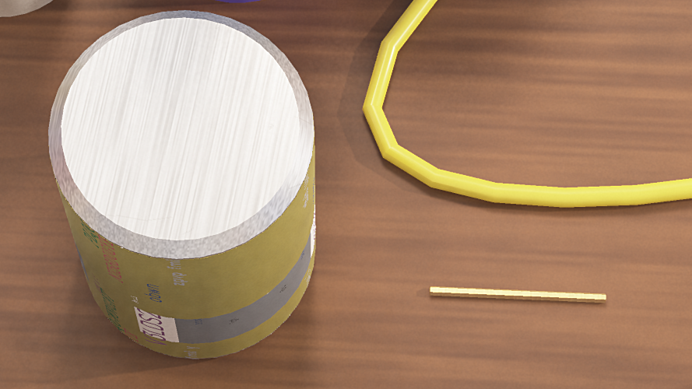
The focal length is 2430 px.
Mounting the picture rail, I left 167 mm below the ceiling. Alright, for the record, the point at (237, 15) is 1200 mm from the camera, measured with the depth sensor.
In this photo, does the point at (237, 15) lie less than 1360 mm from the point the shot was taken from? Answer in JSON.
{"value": true}
